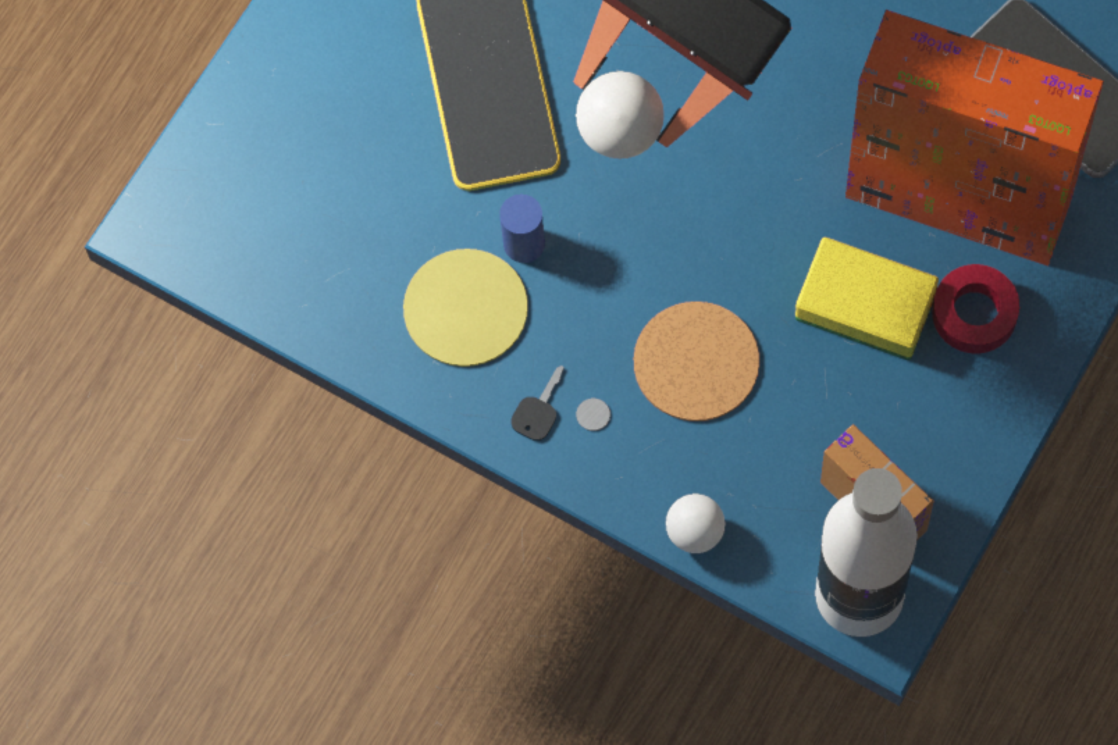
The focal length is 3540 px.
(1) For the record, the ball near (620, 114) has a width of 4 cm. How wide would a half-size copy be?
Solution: 2 cm
